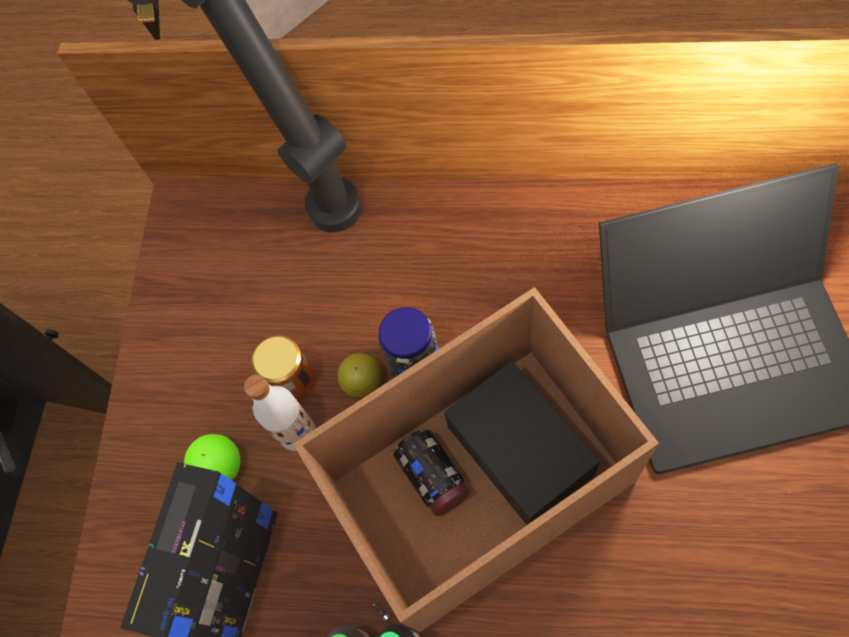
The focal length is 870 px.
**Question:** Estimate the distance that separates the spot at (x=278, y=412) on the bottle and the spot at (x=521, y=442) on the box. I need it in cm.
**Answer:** 34

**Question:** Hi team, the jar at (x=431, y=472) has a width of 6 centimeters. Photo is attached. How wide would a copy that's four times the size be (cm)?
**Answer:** 24

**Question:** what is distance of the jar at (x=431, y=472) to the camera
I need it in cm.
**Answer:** 116

